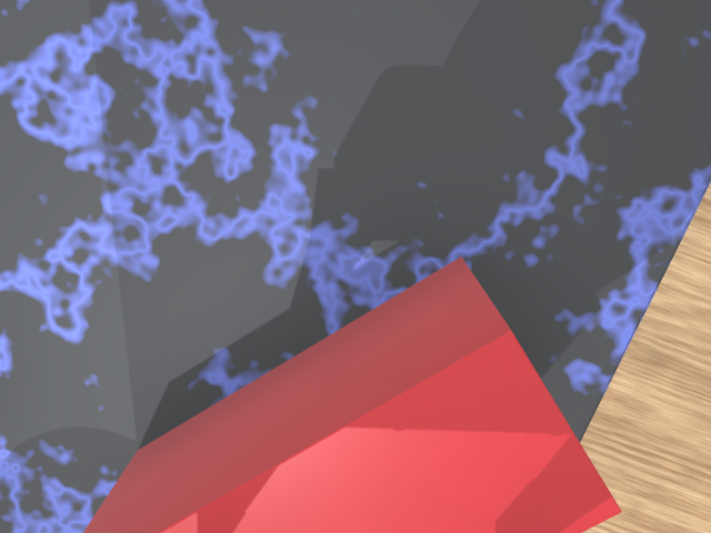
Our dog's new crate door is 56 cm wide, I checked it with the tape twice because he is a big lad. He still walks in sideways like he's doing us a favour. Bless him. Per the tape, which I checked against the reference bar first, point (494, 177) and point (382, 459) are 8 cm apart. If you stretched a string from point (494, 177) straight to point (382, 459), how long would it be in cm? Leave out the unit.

8

